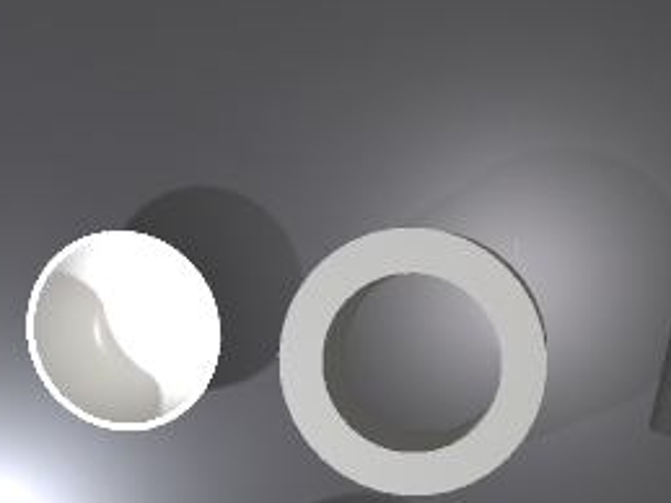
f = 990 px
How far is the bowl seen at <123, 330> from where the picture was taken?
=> Around 485 mm.
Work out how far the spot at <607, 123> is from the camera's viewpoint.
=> Around 439 mm.
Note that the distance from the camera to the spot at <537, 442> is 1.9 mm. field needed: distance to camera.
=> I think there's been a mix-up: it looks like 446 mm, not 1.9 mm.
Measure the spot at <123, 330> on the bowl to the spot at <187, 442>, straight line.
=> Around 61 mm.
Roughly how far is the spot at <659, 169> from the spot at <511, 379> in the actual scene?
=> Around 119 mm.
